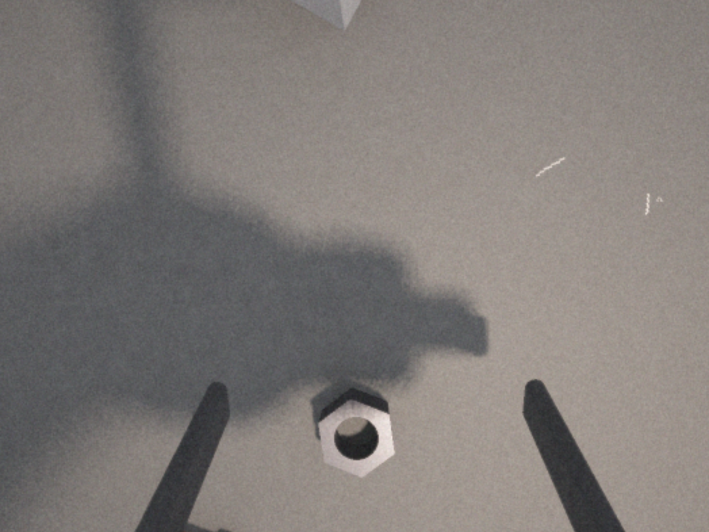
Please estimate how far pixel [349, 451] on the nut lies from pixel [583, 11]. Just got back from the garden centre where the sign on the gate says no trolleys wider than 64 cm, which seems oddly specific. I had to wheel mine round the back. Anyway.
Approximately 18 cm.
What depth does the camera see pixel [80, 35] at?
Somewhere near 20 cm.
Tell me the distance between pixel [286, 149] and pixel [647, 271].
roughly 14.1 cm
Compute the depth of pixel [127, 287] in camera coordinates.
The camera is 20.9 cm from pixel [127, 287].
